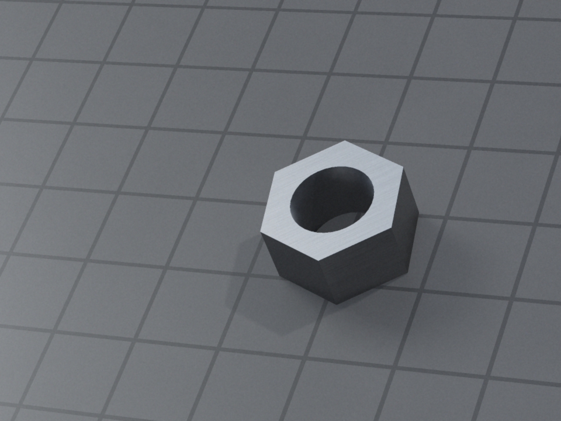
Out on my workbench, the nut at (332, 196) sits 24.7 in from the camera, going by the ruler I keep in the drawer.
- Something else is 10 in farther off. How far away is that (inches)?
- Going by the figure you gave, it's 34.7 in.
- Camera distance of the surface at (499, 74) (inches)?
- The camera is separated from the surface at (499, 74) by 25.7 in.
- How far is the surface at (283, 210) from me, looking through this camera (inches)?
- The distance from the camera to the surface at (283, 210) is 24.1 in.
